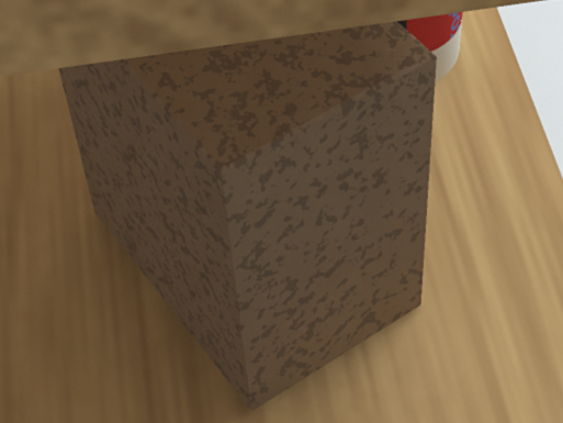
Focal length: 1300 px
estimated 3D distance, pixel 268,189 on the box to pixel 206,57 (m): 0.033
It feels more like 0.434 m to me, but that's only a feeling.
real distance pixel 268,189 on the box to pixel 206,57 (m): 0.033
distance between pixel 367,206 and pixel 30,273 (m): 0.115
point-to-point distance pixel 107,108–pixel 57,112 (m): 0.1
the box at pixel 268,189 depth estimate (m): 0.282
